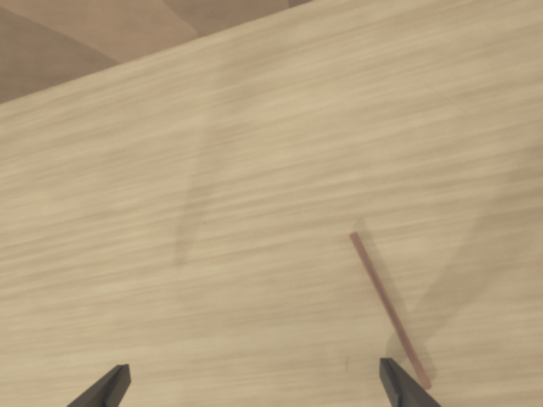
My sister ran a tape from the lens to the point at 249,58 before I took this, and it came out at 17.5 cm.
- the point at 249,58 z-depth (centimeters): 17.5
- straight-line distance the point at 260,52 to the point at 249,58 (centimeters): 0.6
